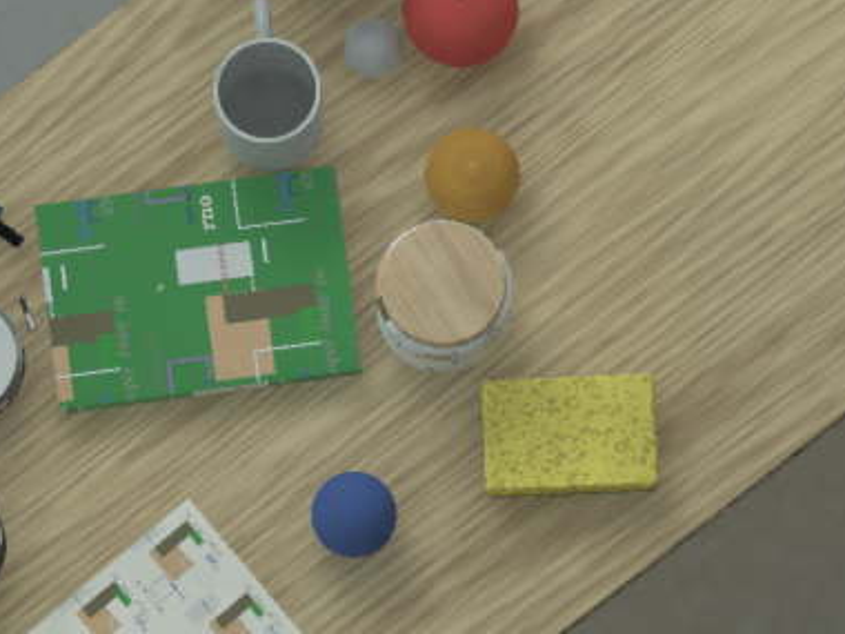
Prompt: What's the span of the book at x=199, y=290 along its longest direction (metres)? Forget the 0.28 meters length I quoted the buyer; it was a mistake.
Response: 0.2

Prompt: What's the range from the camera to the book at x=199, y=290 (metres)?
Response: 3.95

